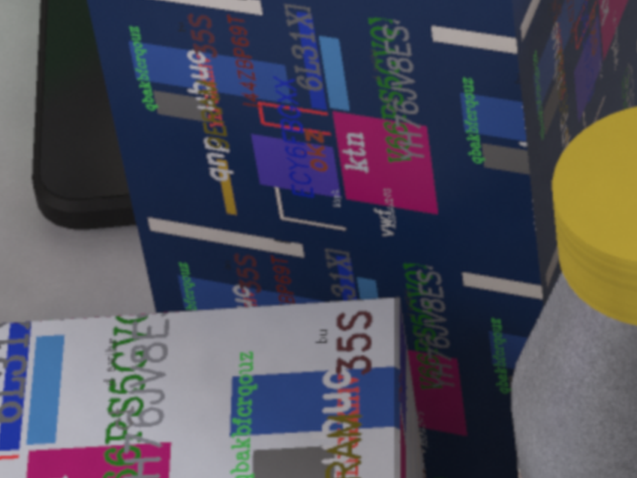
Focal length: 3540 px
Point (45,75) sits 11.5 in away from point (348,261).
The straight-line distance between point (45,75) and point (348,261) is 11.5 in.
